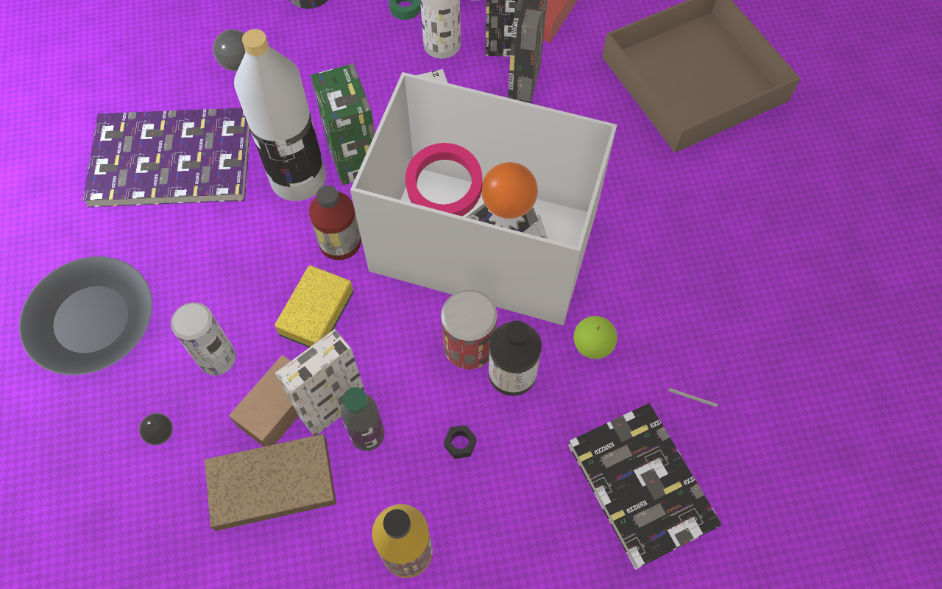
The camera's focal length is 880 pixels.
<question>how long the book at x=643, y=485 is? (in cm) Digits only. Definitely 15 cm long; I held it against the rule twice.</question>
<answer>15</answer>
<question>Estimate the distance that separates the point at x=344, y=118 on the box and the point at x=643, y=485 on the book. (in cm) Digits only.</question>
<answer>53.6</answer>
